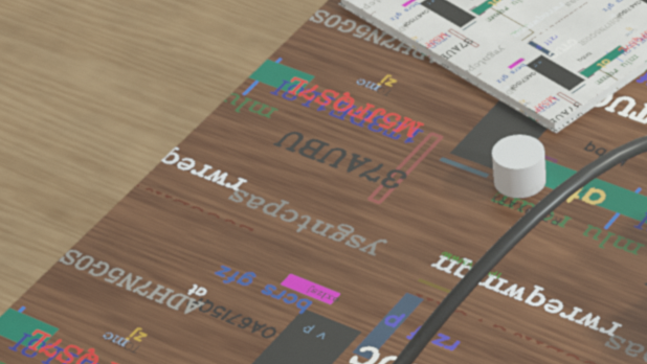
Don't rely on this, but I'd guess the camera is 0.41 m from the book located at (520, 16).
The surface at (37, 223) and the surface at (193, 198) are 1.39 m apart.
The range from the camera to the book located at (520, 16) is 2.44 m.
